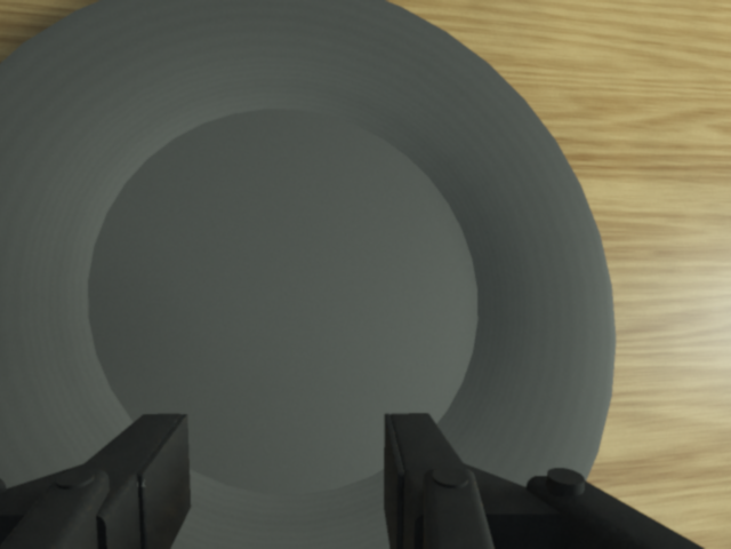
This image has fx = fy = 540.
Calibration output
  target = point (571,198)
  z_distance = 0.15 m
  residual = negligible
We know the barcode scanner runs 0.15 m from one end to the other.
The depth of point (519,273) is 0.14 m.
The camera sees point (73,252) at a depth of 0.12 m.
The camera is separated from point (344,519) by 0.12 m.
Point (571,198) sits 0.15 m from the camera.
